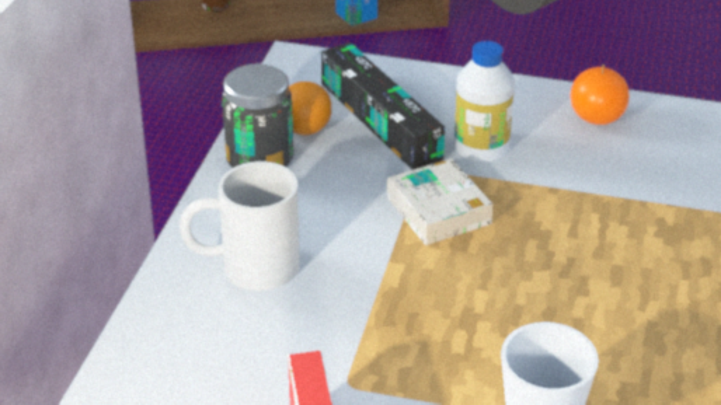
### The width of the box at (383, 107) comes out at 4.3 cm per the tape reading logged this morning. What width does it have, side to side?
4.3 cm

